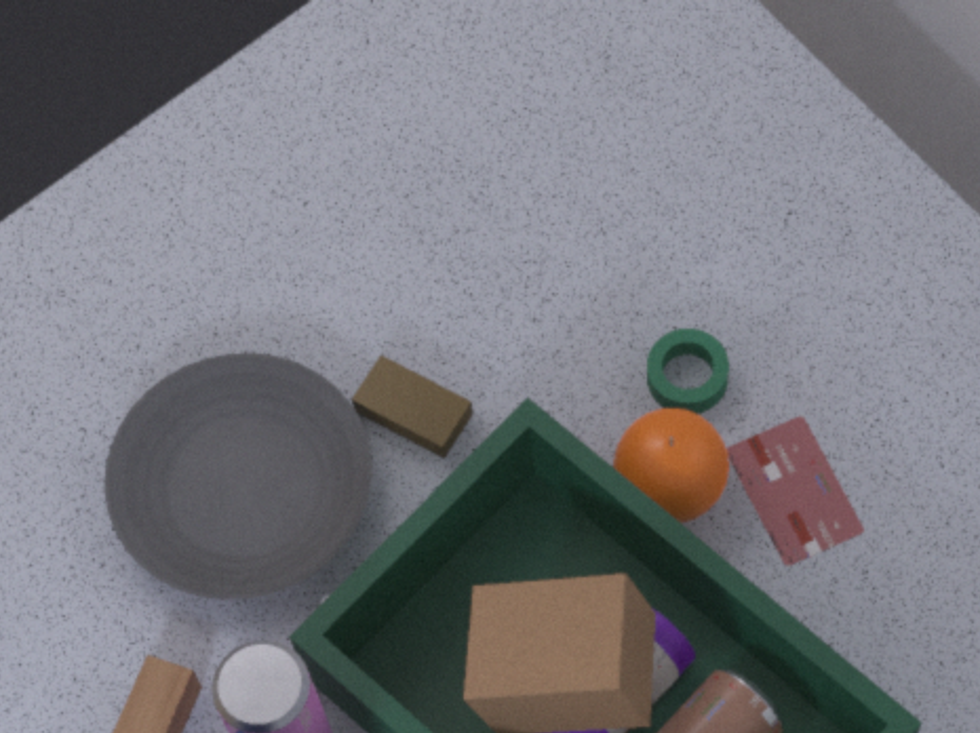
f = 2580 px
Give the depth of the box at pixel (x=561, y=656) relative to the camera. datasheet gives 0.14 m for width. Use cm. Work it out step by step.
Actual span ~ 14.0 cm (given)
Endpoints: (468, 660), (651, 649)
Apparent span = sqrt((651 - 468)**2 + (660 - 649)**2) = 183 px
Distance = focal length * actual span / apparent span = 2580 * 14.0 / 183 = 197.4 cm
